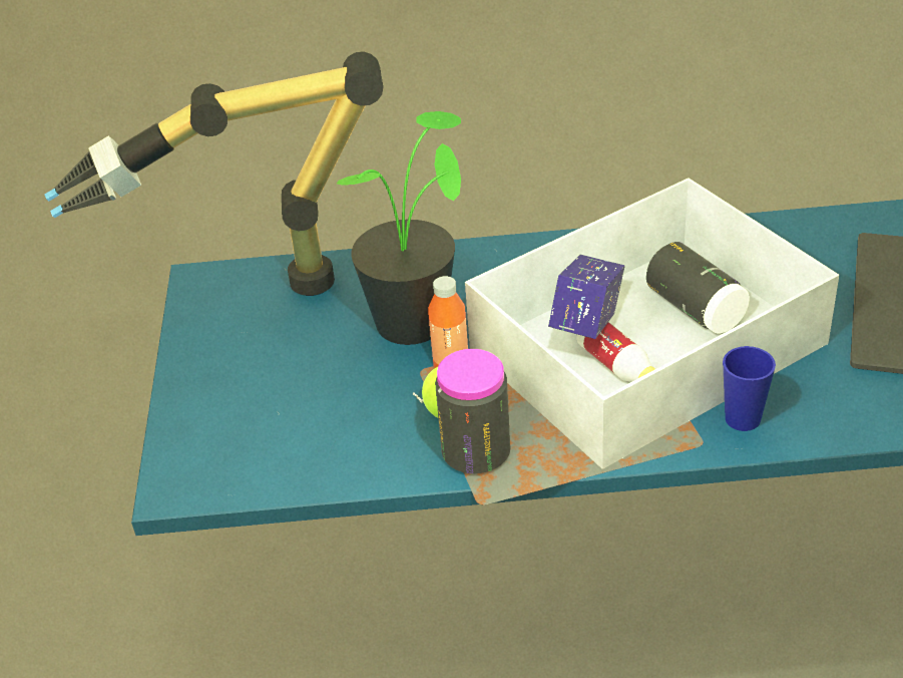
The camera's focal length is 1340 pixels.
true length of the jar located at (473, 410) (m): 0.16
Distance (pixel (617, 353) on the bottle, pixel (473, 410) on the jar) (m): 0.27
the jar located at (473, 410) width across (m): 0.09
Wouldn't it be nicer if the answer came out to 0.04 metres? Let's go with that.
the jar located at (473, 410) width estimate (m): 0.09
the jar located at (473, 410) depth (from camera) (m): 1.64
